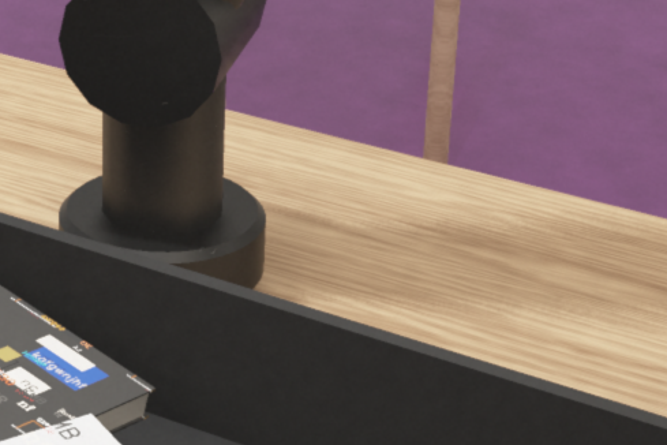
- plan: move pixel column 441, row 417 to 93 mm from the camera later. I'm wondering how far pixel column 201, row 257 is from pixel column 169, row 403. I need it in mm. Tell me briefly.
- 102 mm or so.
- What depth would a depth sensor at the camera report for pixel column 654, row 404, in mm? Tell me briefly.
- About 1086 mm from the camera.
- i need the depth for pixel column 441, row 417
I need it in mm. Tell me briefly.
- 974 mm.
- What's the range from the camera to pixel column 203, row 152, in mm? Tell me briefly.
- 1124 mm, roughly.
